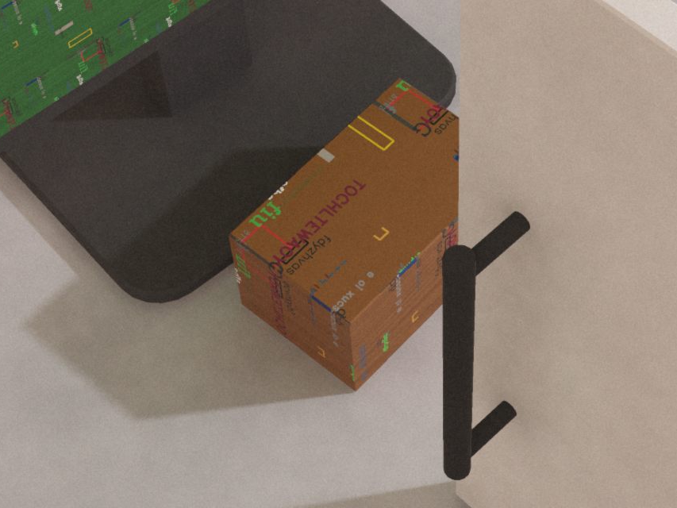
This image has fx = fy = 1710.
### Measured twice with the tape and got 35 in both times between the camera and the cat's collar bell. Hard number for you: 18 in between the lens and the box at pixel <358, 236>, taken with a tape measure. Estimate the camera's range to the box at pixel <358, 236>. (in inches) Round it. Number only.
18

